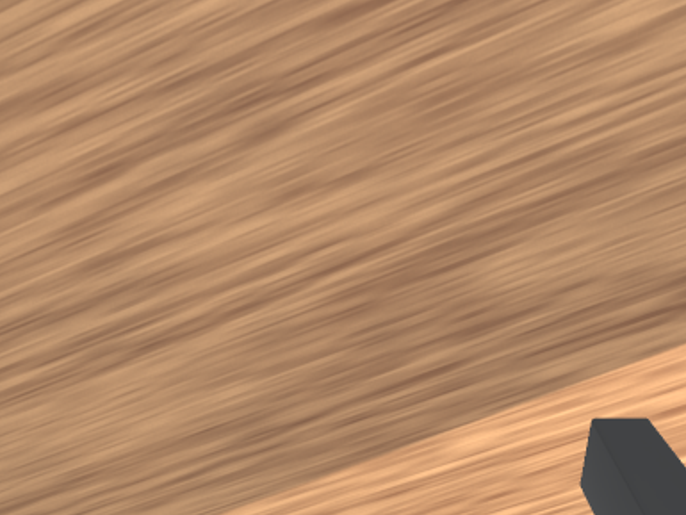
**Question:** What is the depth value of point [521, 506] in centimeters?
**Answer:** 27.7

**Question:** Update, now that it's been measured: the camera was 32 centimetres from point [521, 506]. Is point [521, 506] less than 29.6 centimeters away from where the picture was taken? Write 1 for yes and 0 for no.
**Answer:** 0

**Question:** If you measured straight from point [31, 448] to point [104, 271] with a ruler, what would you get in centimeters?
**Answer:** 8.2

